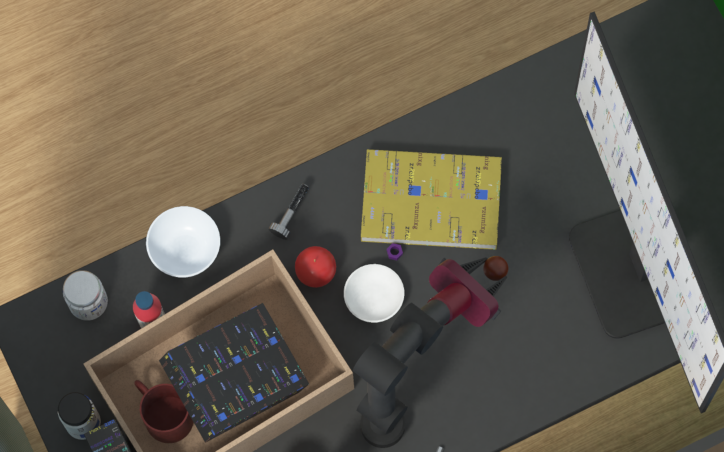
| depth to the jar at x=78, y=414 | 4.03 meters |
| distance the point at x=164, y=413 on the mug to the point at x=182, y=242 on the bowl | 0.31 meters |
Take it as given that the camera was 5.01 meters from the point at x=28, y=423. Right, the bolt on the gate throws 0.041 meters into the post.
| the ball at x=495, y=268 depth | 4.02 meters |
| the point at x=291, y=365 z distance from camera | 4.07 meters |
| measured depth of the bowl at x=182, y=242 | 4.23 meters |
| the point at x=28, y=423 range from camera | 5.01 meters |
